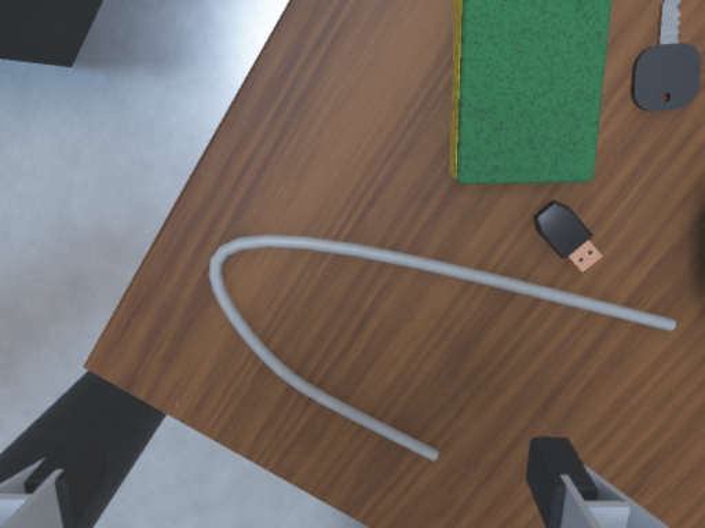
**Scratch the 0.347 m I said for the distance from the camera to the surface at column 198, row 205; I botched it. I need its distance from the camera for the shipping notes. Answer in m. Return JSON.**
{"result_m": 0.266}

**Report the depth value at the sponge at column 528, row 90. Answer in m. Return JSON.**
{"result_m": 0.221}

